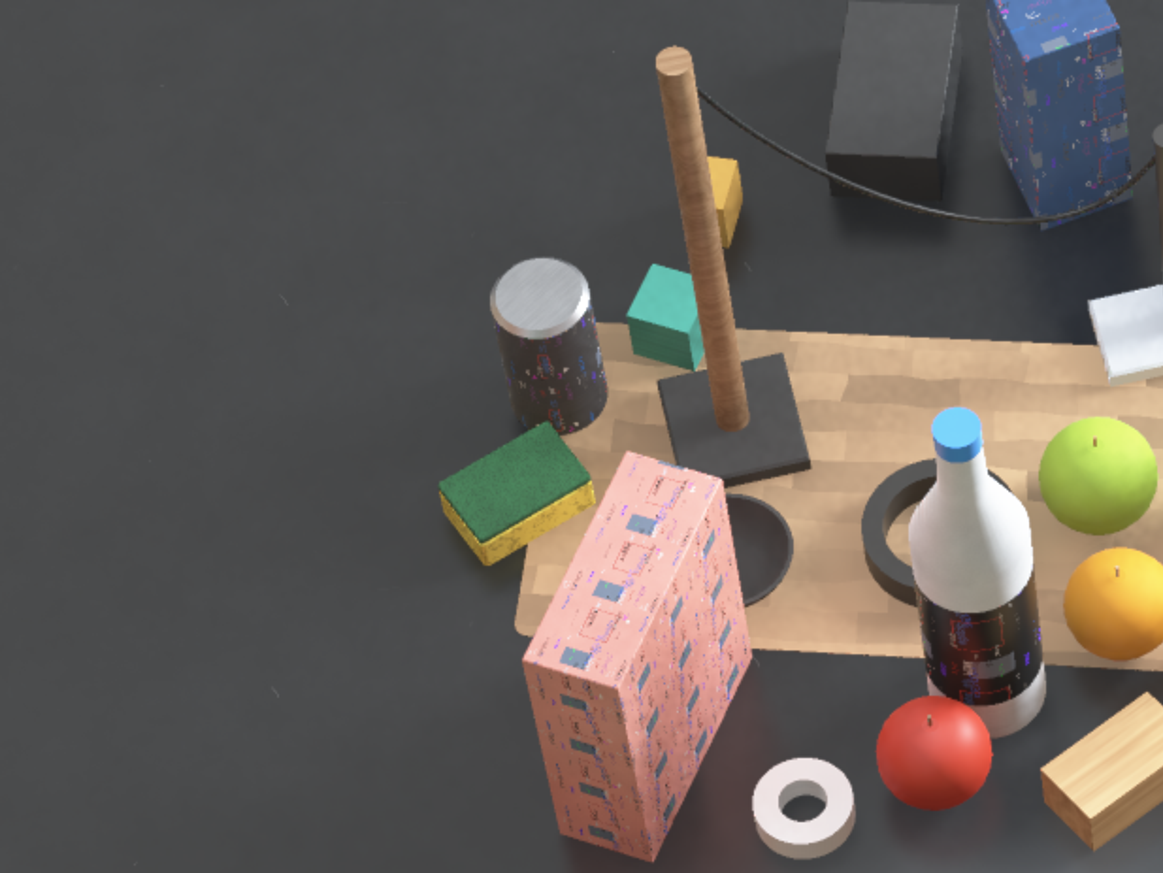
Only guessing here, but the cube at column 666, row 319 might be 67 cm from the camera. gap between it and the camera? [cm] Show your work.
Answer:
True size: about 4.8 cm
Endpoints: (631, 305), (698, 324)
Size in the image = sqrt((698 - 631)^2 + (324 - 305)^2) = 70 px
Focal length: about 7040 px
Distance from the camera = focal length * true size / size in the image = 7040 * 4.8 / 70 = 482.7 cm
